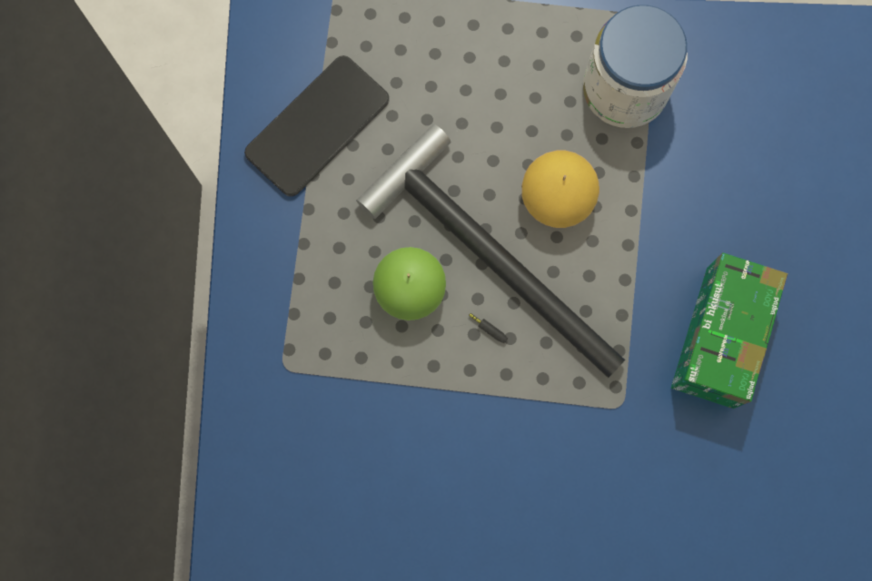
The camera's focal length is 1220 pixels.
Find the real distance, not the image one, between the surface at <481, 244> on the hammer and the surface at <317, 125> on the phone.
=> ~21.1 cm
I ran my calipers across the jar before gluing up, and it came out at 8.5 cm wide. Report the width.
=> 8.5 cm
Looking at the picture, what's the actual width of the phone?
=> ~7.2 cm
